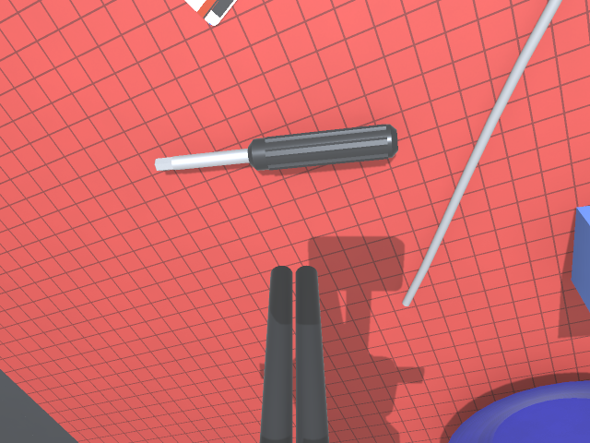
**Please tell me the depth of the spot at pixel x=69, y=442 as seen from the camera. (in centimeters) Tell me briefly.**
Somewhere near 189 cm.

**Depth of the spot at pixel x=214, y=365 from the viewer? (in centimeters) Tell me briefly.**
35.5 cm or so.

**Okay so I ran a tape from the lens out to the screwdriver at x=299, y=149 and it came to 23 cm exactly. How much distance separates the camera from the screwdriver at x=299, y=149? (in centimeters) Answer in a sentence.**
You said it's 23 cm.

